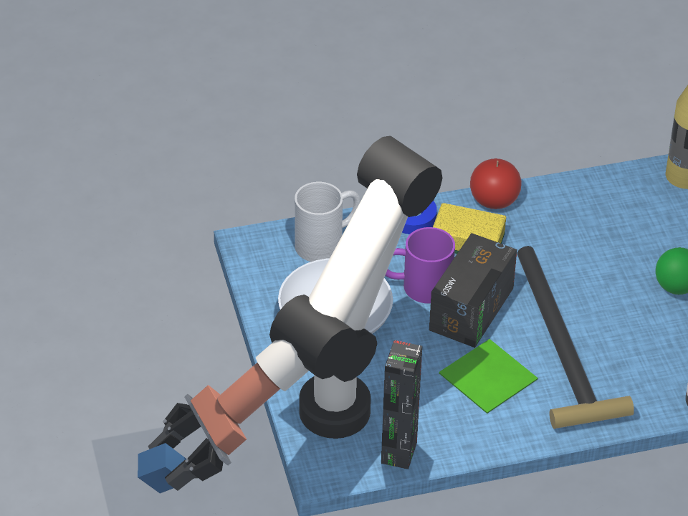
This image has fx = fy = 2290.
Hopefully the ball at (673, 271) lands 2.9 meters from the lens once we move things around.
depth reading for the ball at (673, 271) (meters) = 3.2
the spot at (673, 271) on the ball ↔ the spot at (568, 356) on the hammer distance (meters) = 0.21
